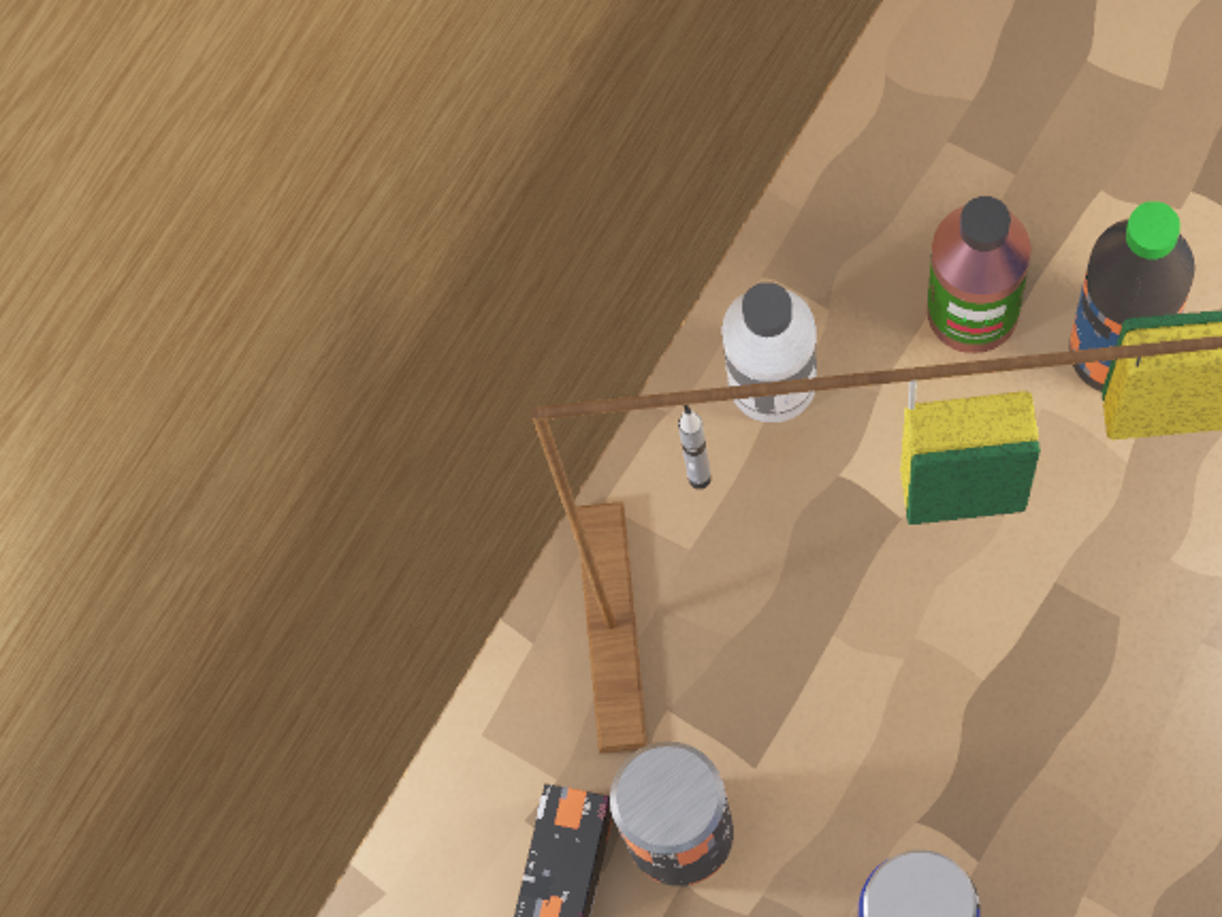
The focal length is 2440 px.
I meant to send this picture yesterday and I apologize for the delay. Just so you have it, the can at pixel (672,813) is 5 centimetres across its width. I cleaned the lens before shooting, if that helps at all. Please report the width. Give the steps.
Physical span: about 5.0 cm, as given
No estimate is needed, so the answer is 5.0 cm.
